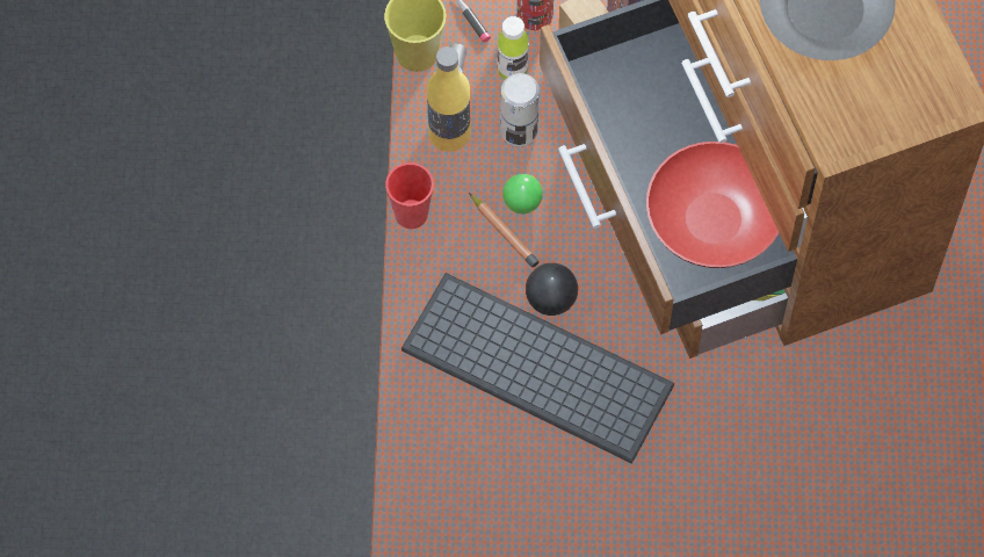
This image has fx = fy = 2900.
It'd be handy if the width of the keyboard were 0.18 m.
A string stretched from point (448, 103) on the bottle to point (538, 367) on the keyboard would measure 0.39 m.
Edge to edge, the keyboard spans 0.13 m.
